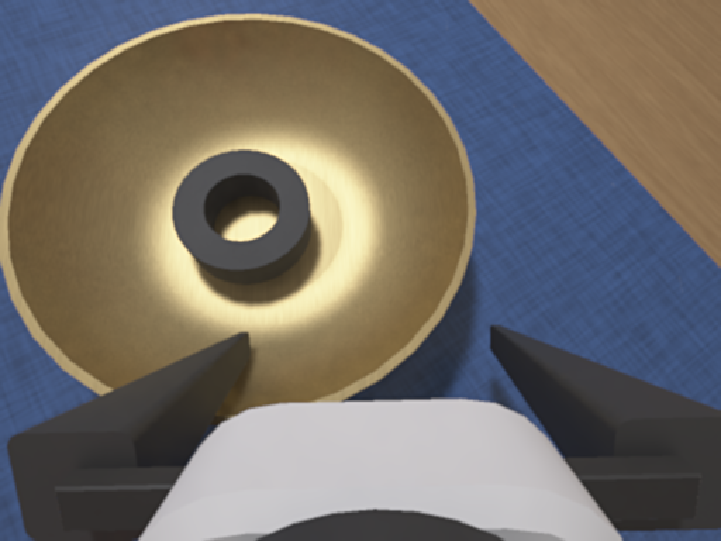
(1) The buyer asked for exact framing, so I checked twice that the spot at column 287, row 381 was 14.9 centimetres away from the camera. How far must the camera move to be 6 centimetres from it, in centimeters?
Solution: 8.9 centimetres
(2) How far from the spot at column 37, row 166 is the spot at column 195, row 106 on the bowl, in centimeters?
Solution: 7.1 centimetres
